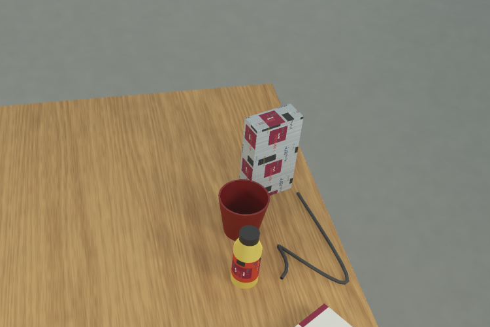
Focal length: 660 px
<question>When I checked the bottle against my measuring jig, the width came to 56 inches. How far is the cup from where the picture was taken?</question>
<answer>43.7 inches.</answer>
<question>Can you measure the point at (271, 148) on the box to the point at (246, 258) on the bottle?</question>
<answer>8.3 inches.</answer>
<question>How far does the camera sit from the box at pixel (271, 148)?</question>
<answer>42.6 inches.</answer>
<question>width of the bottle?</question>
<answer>I think there's been a mix-up: it looks like 1.6 inches, not 56 inches.</answer>
